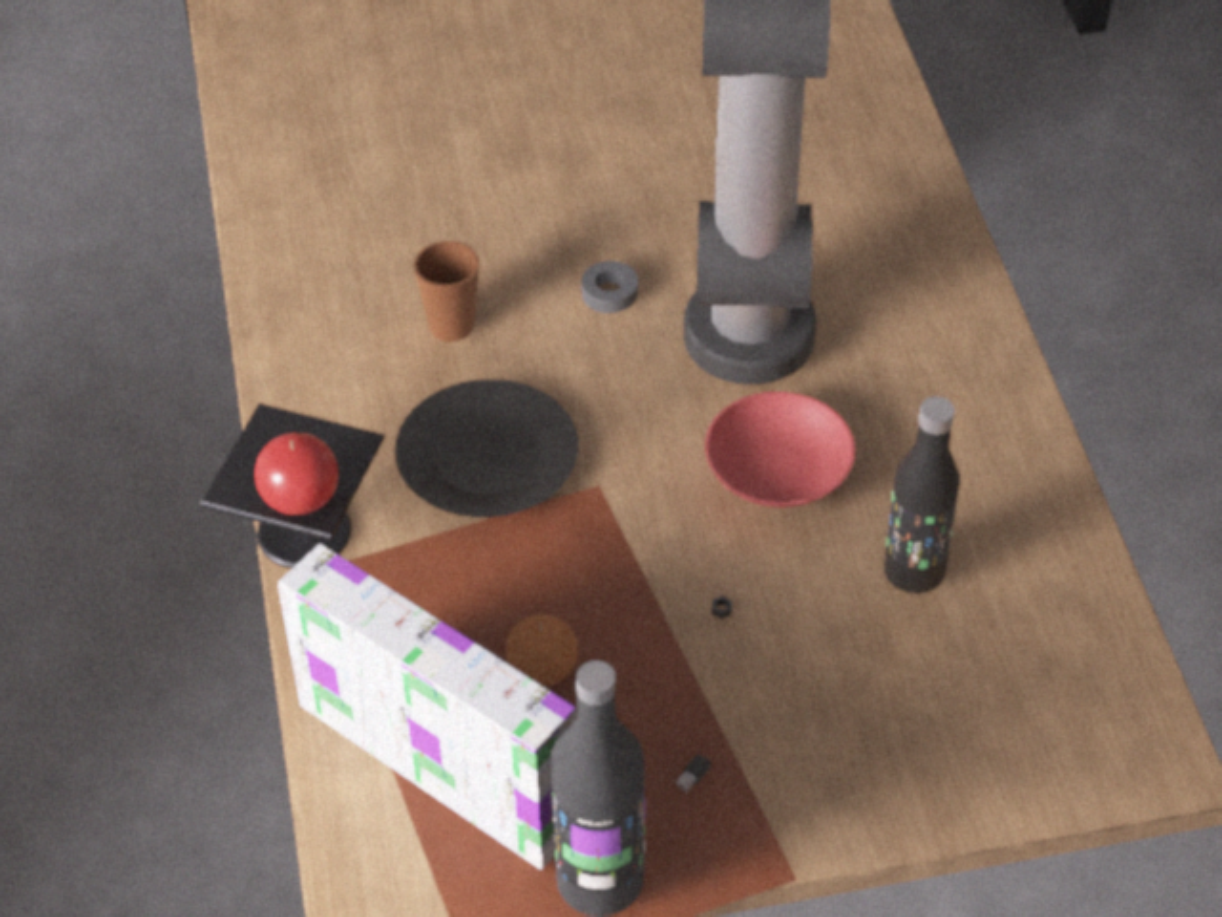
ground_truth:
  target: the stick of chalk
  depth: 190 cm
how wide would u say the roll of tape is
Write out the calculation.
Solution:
Distance ≈ 253.2 cm
Edges: (583, 287), (636, 287)
Apparent size = 636 - 583 = 53 px
Focal length ≈ 2390 px
True size = distance * apparent size / focal length = 253.2 * 53 / 2390 = 5.6 cm
